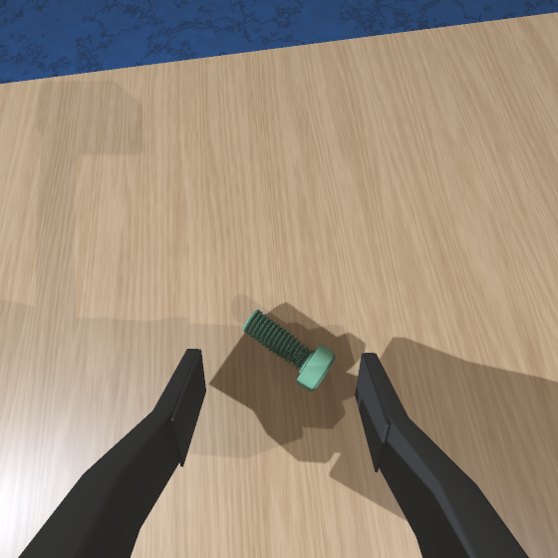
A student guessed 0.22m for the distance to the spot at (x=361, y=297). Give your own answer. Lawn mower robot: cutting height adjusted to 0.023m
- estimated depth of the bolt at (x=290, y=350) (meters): 0.125
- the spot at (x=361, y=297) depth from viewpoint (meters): 0.143
